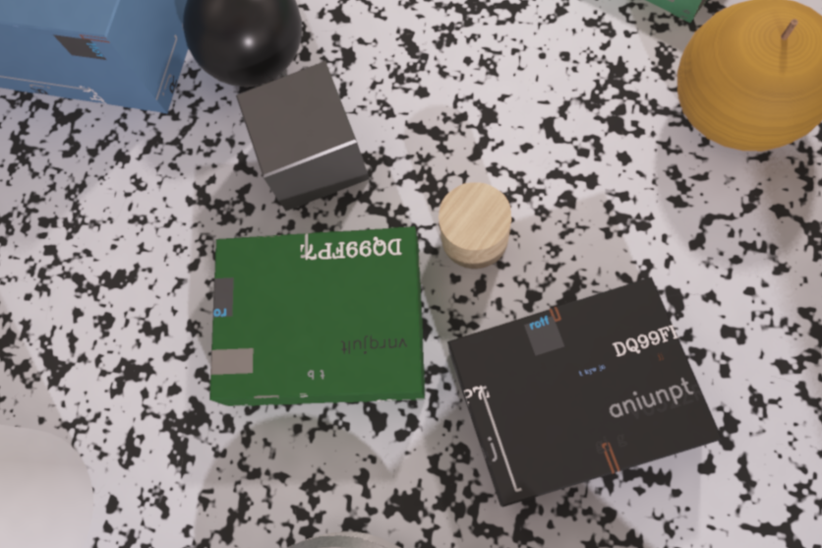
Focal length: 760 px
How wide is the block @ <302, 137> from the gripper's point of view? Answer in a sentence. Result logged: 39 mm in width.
The block @ <302, 137> measures 39 mm across.
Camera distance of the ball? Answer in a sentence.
The camera is separated from the ball by 309 mm.
